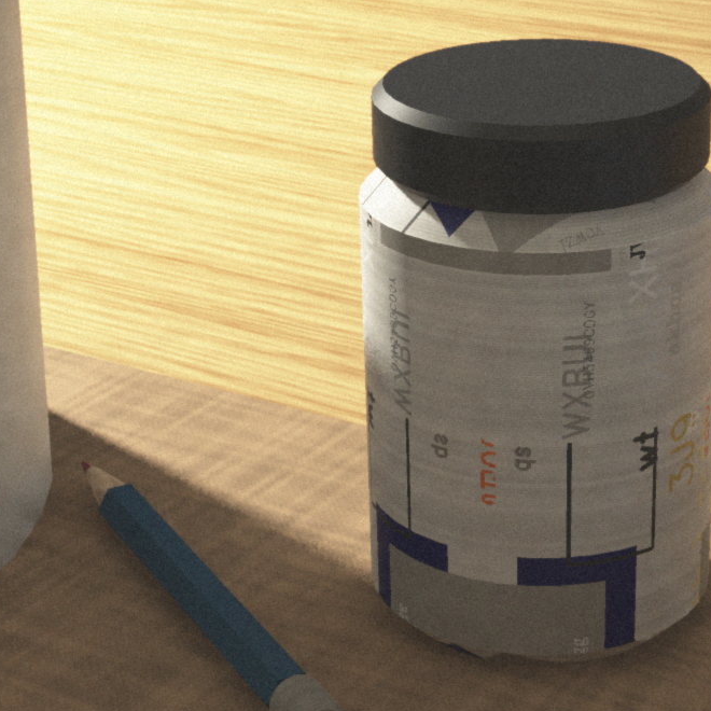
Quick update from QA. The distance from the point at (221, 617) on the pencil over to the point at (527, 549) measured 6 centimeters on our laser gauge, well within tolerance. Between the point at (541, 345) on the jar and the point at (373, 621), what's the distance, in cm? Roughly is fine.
8 centimeters
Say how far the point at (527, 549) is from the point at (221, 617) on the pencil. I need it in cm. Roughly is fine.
6 centimeters
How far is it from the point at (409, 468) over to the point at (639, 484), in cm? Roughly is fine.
4 centimeters
